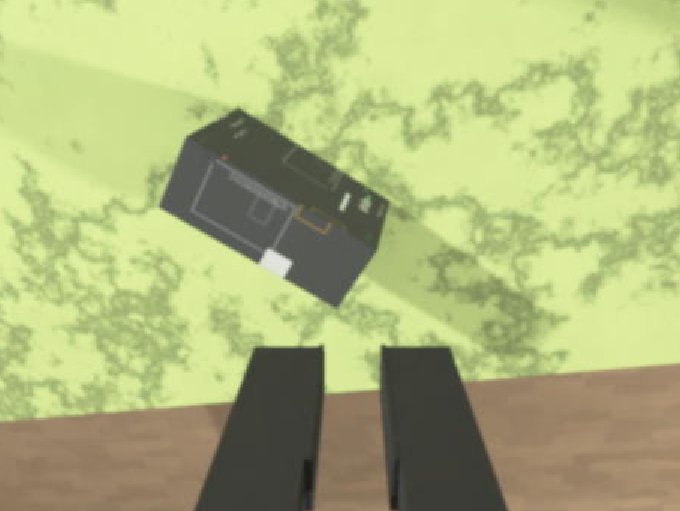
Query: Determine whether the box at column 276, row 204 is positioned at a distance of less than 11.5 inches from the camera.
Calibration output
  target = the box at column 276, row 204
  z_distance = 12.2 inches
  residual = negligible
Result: No.
